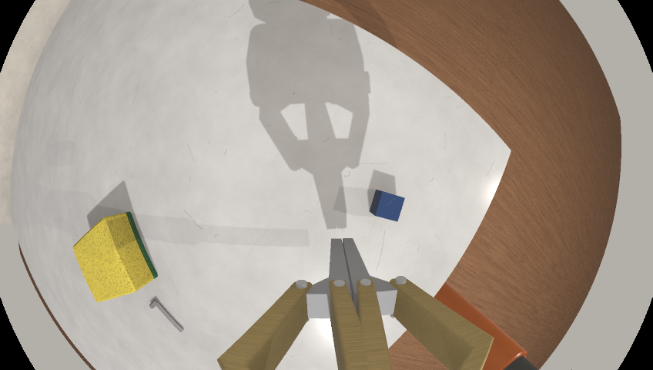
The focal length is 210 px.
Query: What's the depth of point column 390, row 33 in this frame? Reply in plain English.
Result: That's 857 mm.
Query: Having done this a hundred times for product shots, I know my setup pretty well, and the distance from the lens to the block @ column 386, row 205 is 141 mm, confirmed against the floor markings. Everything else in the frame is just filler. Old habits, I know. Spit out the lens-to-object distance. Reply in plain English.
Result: Using the given value, 141 mm.
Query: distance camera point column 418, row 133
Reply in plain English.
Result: The camera is 157 mm from point column 418, row 133.
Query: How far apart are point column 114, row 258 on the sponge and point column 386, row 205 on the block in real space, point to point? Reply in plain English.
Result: Straight line: 234 mm.
